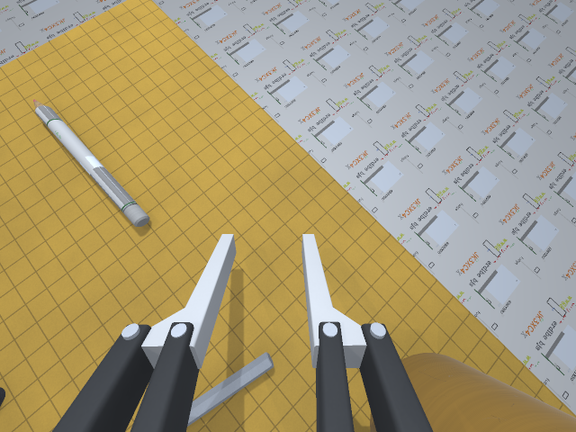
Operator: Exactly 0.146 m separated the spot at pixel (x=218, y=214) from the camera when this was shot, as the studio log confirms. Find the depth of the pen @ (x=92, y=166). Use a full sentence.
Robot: The pen @ (x=92, y=166) sits 0.141 m from the camera.
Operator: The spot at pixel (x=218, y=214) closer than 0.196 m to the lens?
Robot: Yes.
